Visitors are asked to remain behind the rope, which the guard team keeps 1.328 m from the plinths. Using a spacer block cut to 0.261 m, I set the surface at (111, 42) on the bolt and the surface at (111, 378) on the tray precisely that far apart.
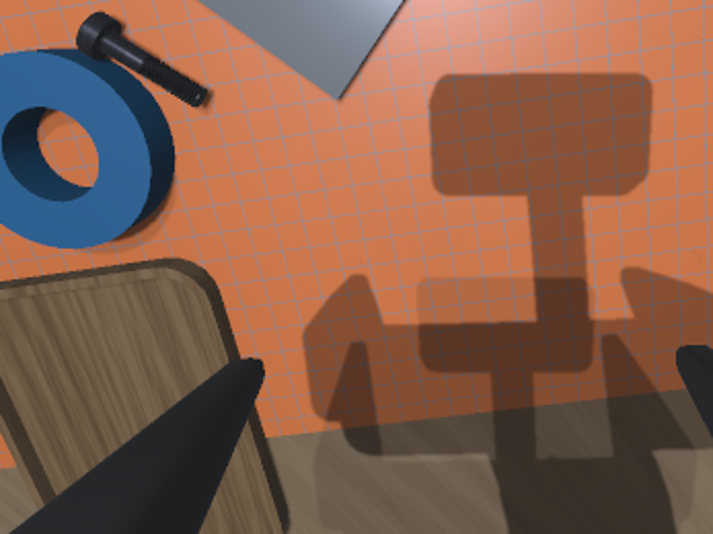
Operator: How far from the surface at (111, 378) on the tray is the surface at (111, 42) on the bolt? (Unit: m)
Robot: 0.261 m
